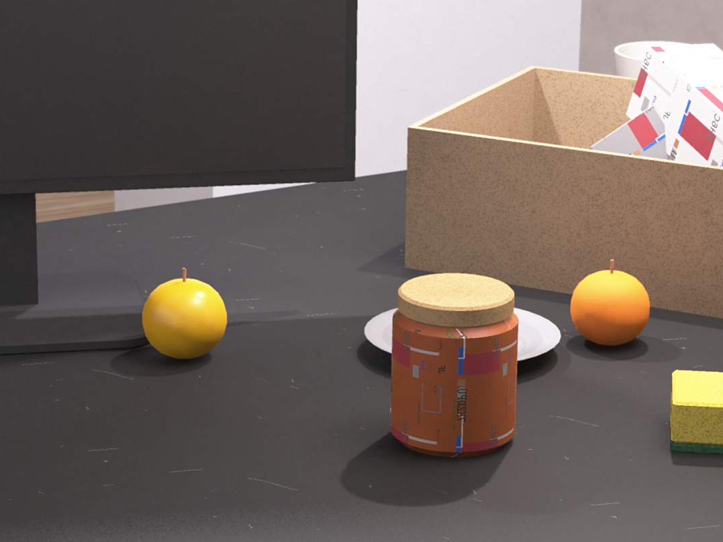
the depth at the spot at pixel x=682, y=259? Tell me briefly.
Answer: Depth: 2 m.
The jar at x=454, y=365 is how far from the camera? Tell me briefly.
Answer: I'd say 1.68 m.
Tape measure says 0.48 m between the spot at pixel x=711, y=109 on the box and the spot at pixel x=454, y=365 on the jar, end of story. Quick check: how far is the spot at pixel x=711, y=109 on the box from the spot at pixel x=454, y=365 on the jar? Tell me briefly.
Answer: Based on your figure, 0.48 m.
